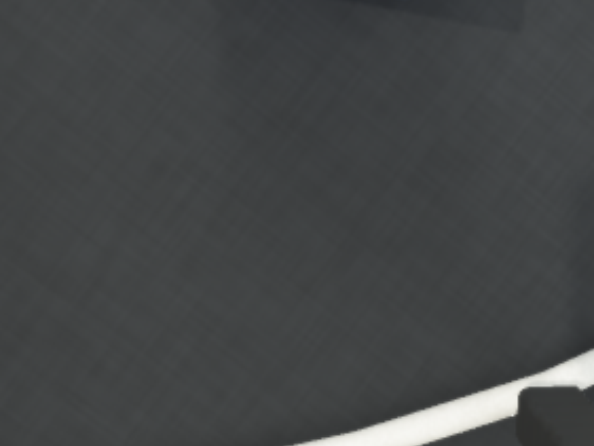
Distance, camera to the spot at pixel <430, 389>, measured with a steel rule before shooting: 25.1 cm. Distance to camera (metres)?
0.251m.
